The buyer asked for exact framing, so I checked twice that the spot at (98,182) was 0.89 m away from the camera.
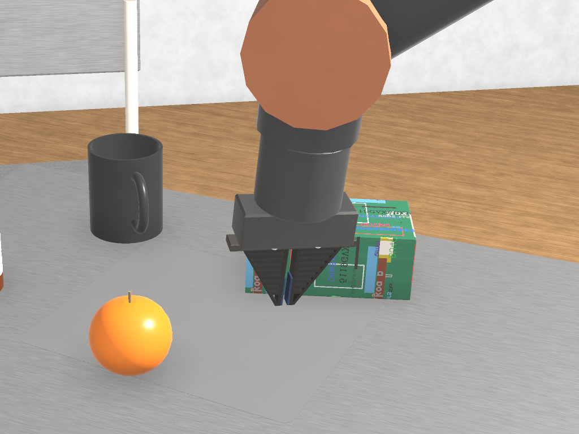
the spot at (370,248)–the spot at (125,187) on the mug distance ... 0.212 m
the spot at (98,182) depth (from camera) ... 0.89 m
